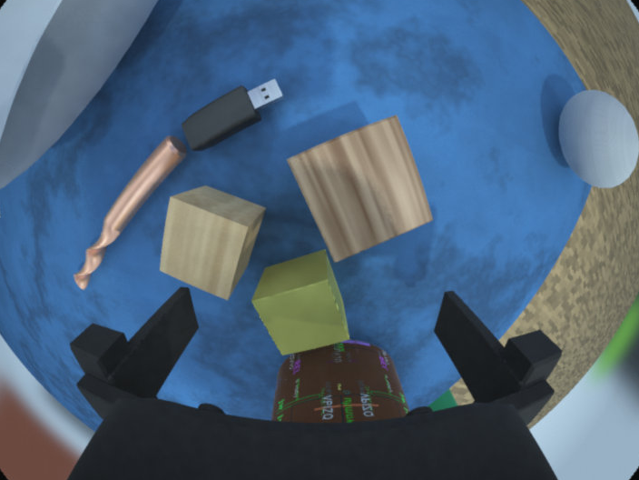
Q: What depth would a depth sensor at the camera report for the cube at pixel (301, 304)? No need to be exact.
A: The camera is separated from the cube at pixel (301, 304) by 9 cm.
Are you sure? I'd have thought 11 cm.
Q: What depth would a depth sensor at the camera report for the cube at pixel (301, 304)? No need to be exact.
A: Measured from the camera, the cube at pixel (301, 304) is 9 cm away.
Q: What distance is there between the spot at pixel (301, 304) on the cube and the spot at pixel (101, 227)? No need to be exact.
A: Measured in 3D, the distance from the spot at pixel (301, 304) on the cube to the spot at pixel (101, 227) is 13 cm.
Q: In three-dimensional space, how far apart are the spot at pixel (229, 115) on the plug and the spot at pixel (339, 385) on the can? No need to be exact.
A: Between the spot at pixel (229, 115) on the plug and the spot at pixel (339, 385) on the can, the distance is 12 cm.
